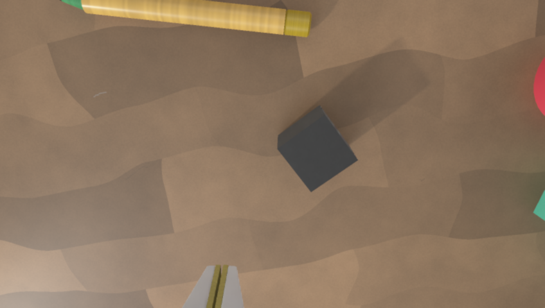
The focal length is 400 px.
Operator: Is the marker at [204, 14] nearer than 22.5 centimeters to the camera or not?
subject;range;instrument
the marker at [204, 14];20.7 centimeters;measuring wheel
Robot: yes
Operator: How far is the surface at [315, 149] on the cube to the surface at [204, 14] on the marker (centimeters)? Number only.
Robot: 9
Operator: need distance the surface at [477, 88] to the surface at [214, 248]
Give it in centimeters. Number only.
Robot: 18.4
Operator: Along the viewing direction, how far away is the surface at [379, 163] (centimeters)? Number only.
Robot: 24
